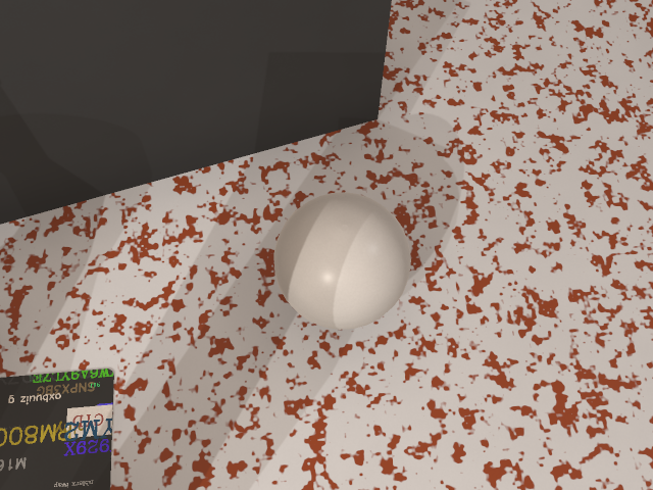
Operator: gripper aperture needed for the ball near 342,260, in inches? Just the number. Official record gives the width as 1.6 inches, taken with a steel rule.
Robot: 1.6
